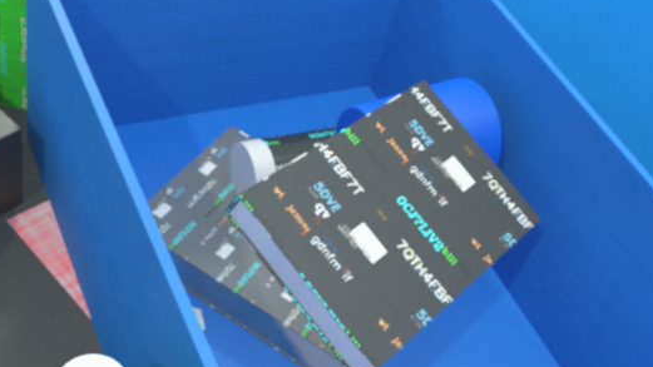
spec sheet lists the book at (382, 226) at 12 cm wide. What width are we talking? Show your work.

Real span = 12.0 cm (as stated)
Answer: 12.0 cm
